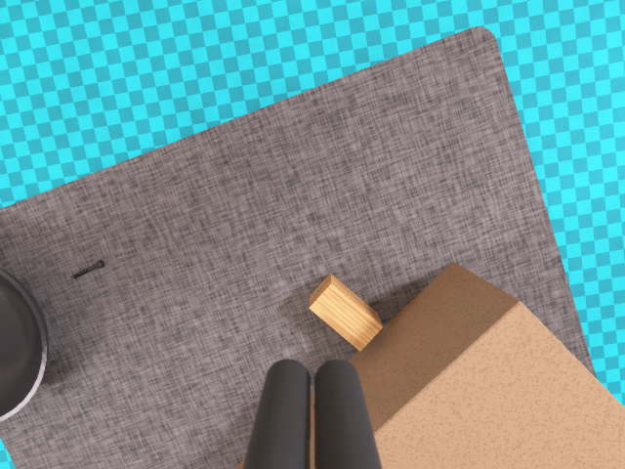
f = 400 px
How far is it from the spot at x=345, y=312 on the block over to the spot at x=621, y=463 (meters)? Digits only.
0.157
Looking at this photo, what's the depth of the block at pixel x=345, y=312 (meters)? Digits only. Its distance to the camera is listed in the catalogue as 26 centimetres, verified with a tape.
0.26
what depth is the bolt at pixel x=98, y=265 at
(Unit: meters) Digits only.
0.283
